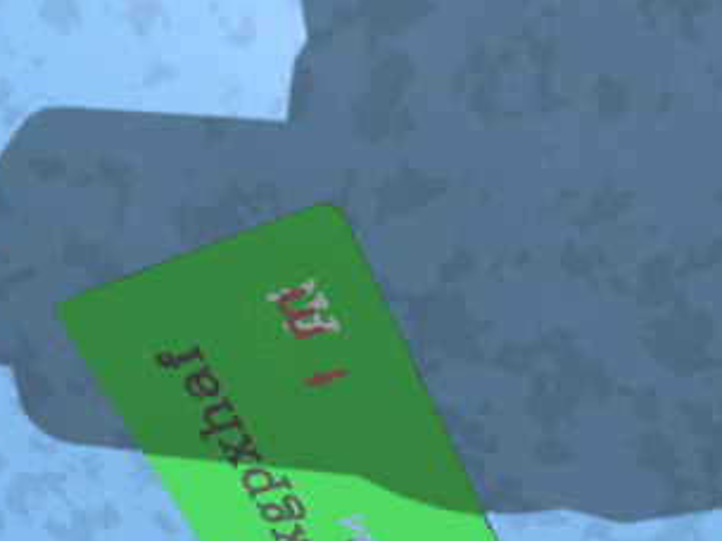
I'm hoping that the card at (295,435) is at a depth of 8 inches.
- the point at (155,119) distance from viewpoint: 6 inches
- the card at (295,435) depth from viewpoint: 7 inches
